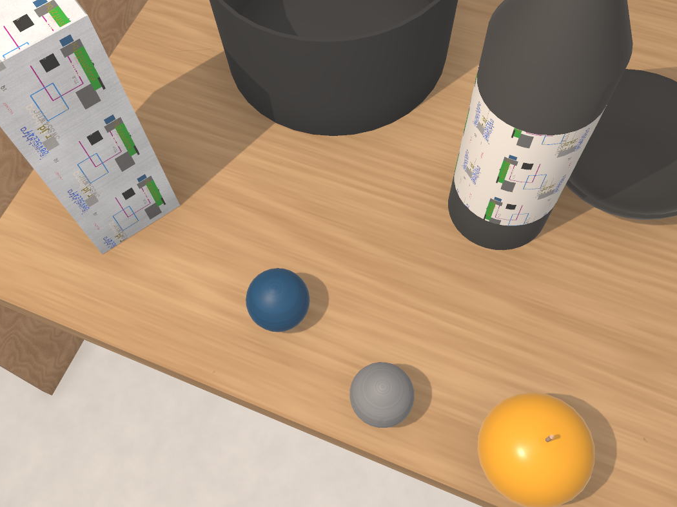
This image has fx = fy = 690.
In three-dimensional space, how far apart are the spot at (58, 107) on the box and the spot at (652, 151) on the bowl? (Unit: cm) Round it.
About 44 cm.
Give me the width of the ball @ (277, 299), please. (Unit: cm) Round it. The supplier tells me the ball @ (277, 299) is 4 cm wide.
4 cm.
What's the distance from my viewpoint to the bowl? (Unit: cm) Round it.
About 50 cm.
